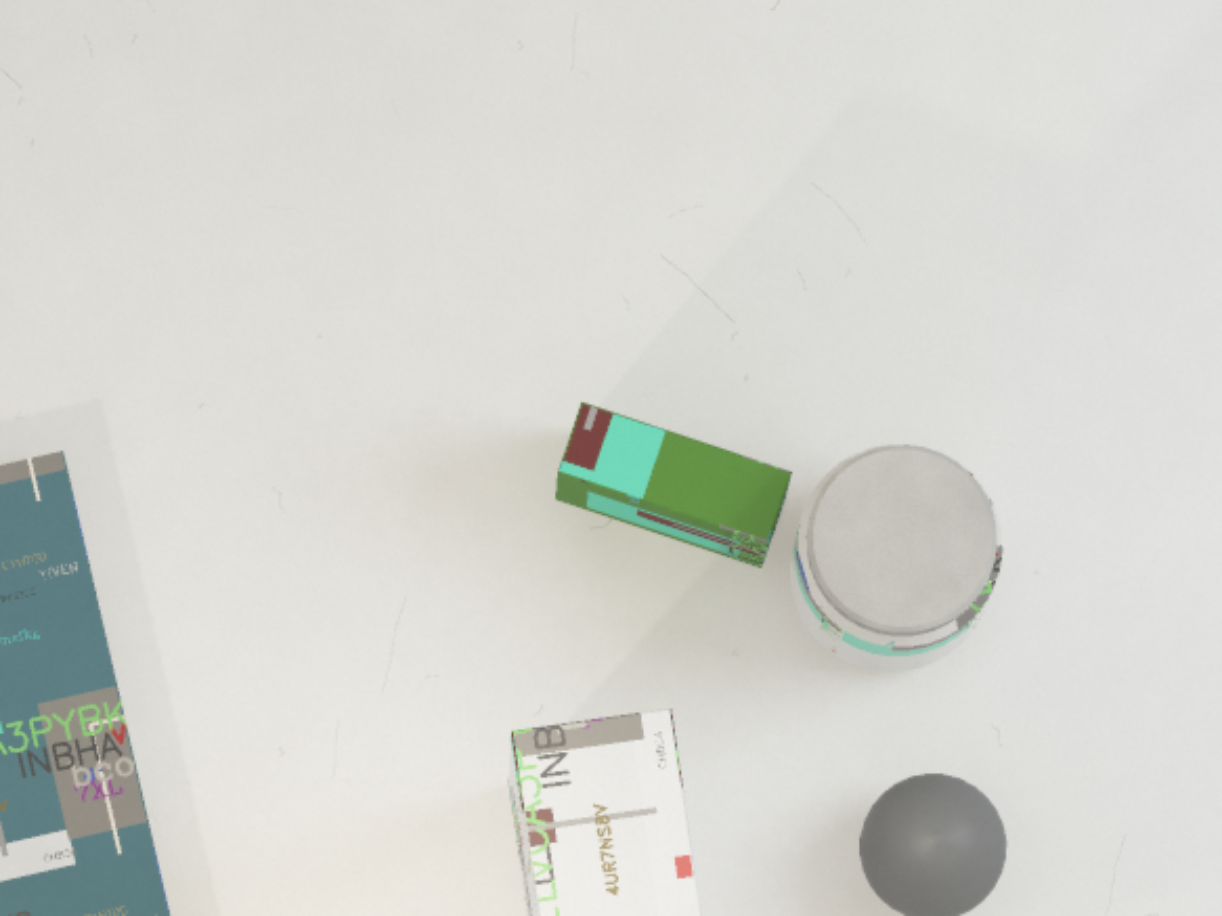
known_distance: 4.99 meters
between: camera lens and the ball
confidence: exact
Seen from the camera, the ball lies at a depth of 4.99 meters.
